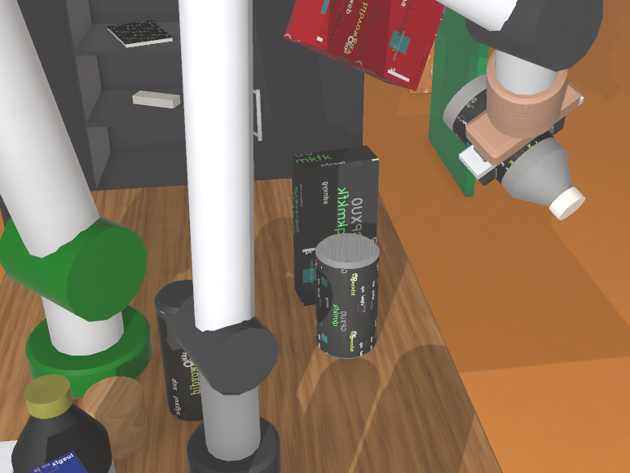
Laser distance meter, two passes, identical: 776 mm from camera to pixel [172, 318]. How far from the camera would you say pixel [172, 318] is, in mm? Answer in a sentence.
The scene depth at pixel [172, 318] is 776 mm.
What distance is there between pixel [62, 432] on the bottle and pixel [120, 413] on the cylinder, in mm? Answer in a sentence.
Taking depth into account, pixel [62, 432] on the bottle and pixel [120, 413] on the cylinder are 179 mm apart.
